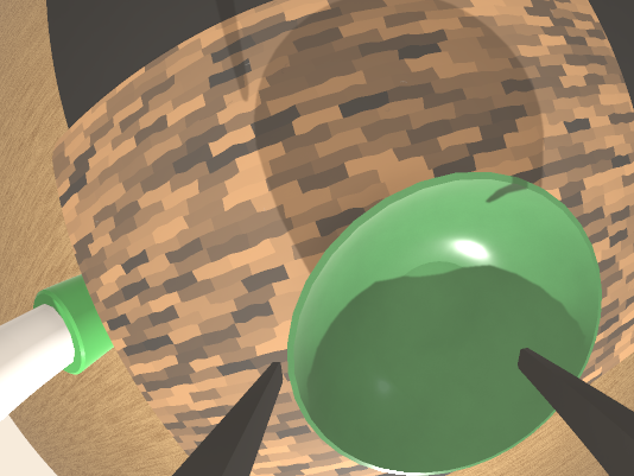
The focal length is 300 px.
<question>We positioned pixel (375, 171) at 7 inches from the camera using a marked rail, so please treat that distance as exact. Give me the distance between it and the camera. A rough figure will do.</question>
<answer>7 inches</answer>
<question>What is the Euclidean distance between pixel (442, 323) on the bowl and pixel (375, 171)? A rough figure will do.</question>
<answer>roughly 4 inches</answer>
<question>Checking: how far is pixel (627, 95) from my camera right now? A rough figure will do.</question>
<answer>roughly 6 inches</answer>
